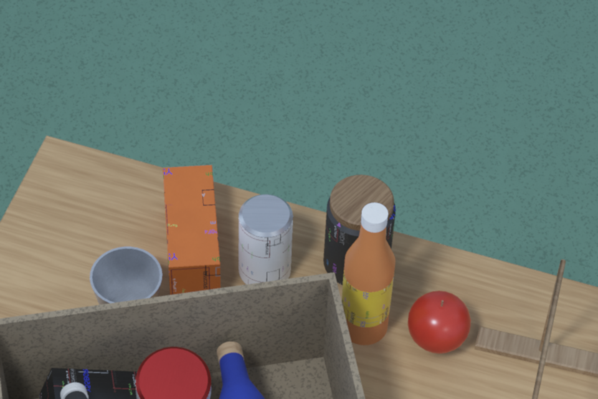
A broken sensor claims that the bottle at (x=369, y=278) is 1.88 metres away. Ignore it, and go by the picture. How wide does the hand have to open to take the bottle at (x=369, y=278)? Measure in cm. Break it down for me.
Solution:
Depth ≈ 212.8 cm
Edges: (344, 271), (393, 276)
Size in pixels = √((393 - 344)² + (276 - 271)²) = 49 px
Focal length ≈ 1800 px
Real size = depth · size in pixels / focal length = 212.8 · 49 / 1800 = 5.8 cm
